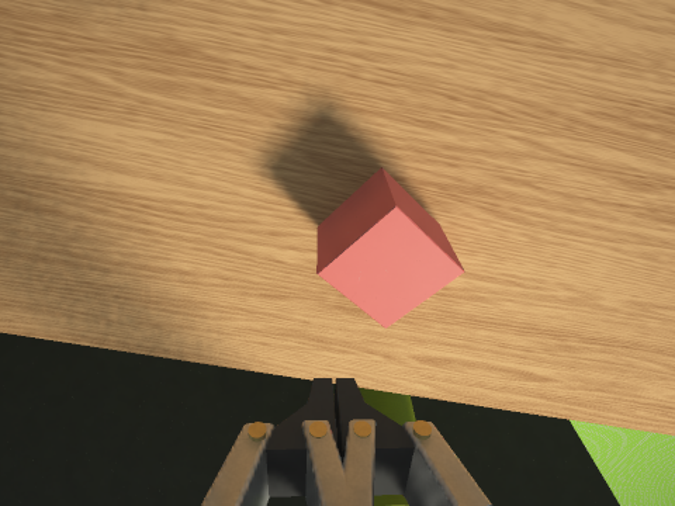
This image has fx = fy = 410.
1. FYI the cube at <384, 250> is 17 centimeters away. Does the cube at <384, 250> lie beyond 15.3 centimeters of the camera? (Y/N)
Y
